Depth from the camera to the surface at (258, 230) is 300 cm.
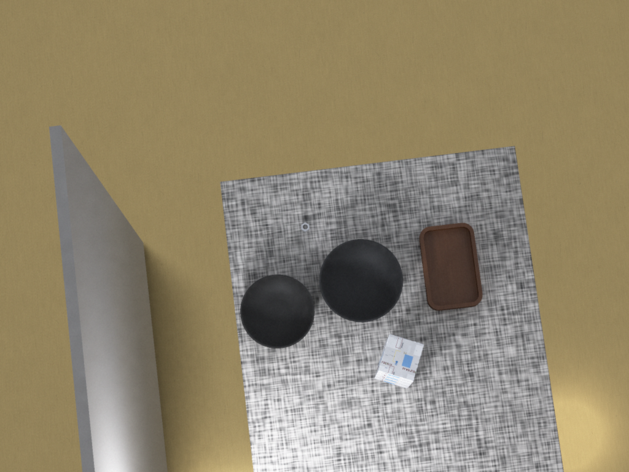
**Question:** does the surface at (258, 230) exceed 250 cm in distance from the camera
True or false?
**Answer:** True.

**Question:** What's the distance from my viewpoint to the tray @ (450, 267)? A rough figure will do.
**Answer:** 298 cm.

